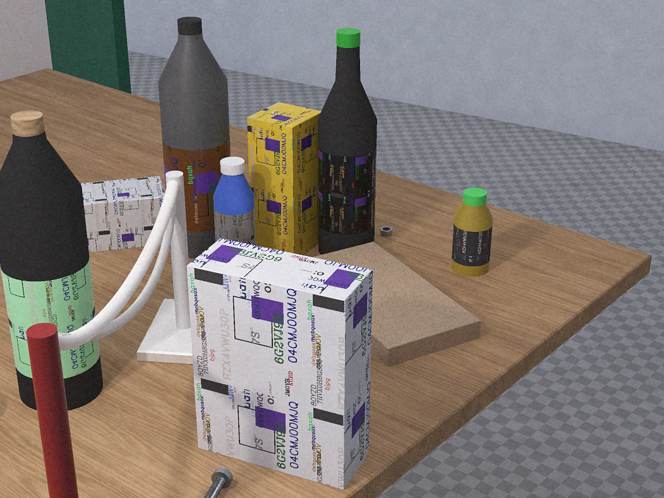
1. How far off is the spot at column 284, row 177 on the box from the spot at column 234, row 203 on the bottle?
It comes to 8.6 centimetres.
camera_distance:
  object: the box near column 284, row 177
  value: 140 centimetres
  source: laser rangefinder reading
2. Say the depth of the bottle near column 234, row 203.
The depth is 135.1 centimetres.
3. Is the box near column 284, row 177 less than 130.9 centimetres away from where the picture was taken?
no
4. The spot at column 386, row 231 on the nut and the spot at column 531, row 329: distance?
Straight line: 29.5 centimetres.
